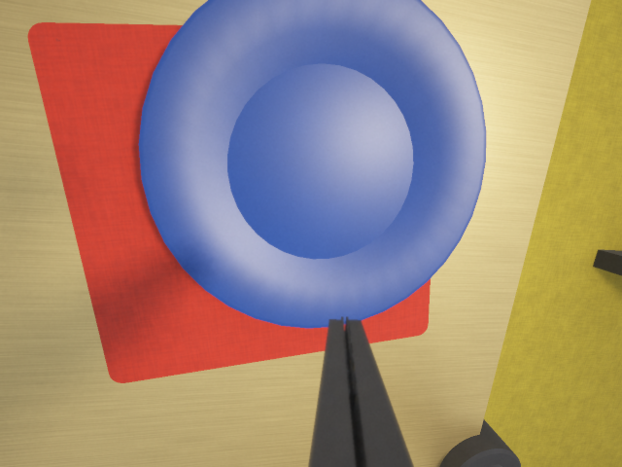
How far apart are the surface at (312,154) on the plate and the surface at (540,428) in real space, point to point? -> 205.9 cm
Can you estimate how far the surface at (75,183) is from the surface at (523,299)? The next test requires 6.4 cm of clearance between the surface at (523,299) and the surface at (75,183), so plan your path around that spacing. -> 161.1 cm
